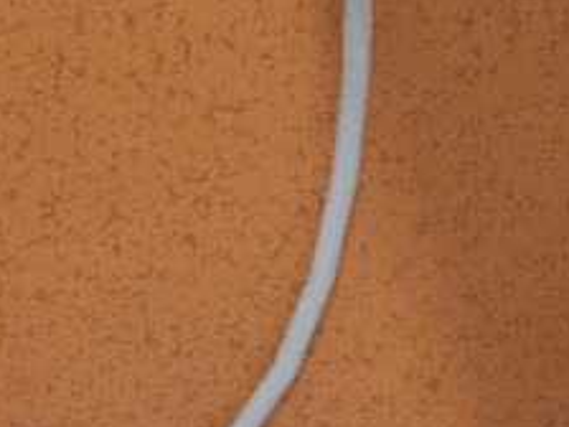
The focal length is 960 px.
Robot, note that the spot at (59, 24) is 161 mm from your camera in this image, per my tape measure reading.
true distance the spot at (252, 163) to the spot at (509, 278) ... 57 mm
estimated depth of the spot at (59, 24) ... 161 mm
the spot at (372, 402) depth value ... 196 mm
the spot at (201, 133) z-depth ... 172 mm
